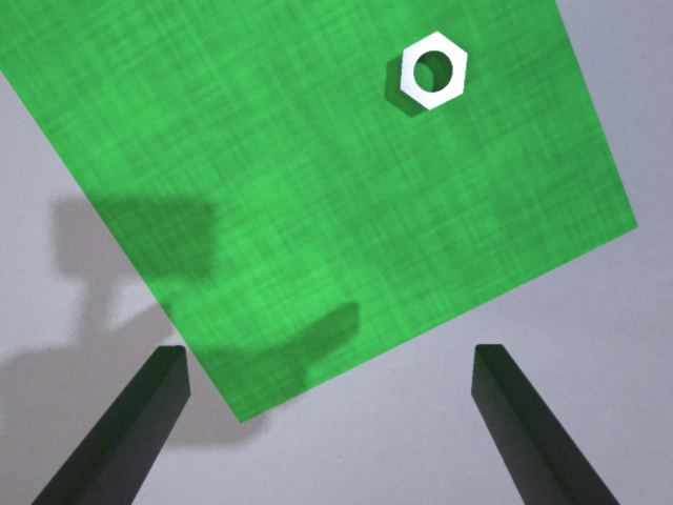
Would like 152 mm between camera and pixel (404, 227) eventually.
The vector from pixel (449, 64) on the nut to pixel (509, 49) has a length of 31 mm.
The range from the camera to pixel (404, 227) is 209 mm.
